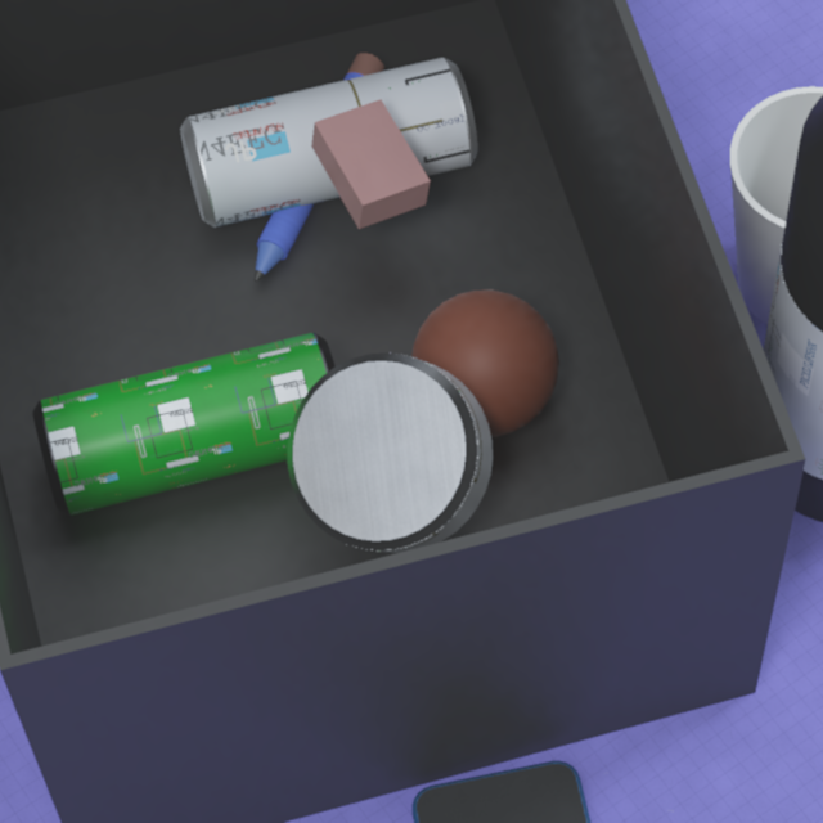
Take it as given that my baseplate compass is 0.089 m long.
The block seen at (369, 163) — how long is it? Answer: roughly 0.054 m
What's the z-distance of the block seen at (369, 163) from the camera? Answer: roughly 1.232 m
